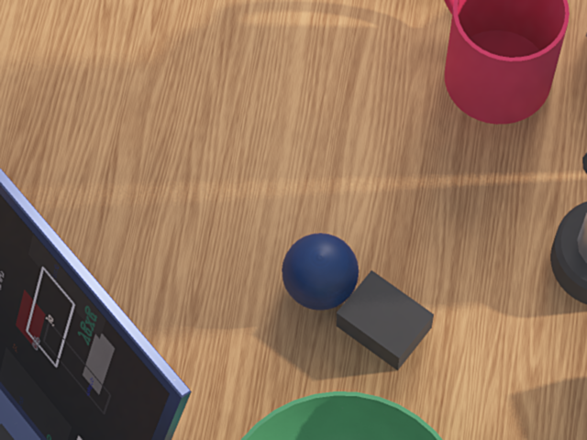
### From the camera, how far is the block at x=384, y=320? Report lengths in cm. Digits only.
120

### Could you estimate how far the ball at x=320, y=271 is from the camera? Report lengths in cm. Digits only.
118.8

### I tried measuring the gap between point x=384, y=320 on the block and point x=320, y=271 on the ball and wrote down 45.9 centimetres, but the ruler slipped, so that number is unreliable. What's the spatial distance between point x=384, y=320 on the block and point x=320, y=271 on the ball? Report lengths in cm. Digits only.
6

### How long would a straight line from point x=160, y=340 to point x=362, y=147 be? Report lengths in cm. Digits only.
21.9

